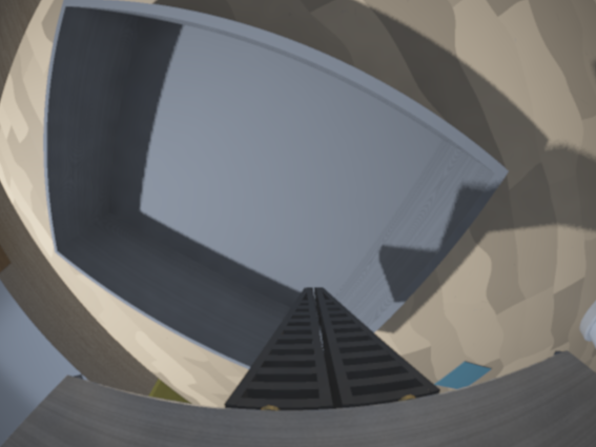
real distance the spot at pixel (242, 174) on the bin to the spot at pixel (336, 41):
0.12m
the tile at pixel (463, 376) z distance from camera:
0.3m
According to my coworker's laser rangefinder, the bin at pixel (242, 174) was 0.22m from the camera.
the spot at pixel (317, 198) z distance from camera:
0.22m
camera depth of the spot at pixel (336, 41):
0.16m
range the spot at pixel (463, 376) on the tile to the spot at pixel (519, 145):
0.32m
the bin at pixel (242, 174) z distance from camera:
0.22m
